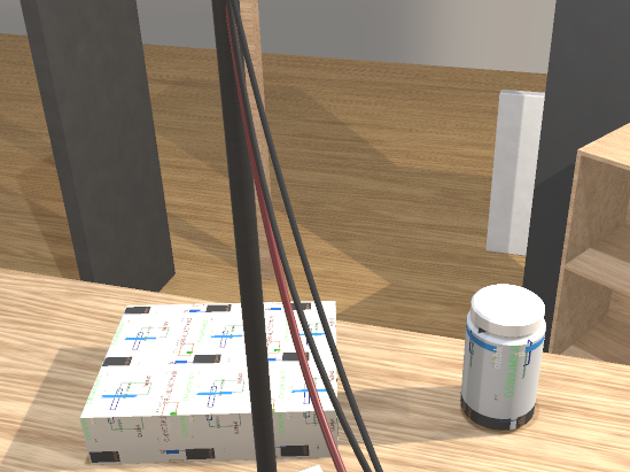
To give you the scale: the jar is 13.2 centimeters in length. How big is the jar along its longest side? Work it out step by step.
Actual size ~ 13.2 cm (your figure)
So the length is 13.2 cm.
